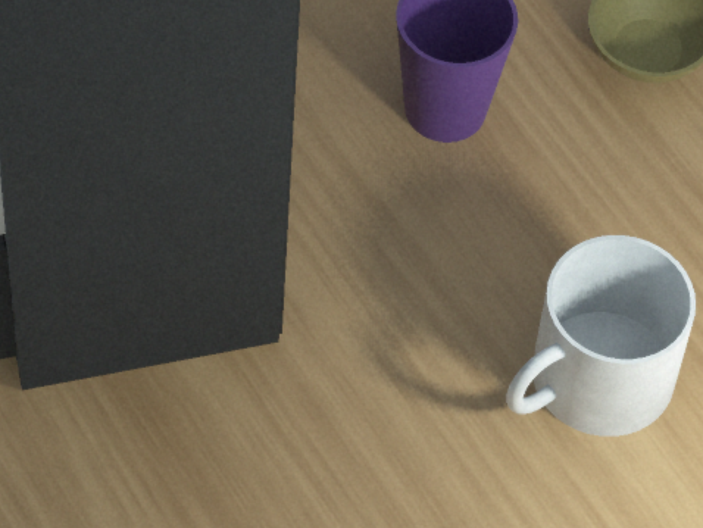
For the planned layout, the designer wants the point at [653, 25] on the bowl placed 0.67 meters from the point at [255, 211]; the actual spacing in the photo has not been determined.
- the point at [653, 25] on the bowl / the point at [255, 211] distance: 0.4 meters
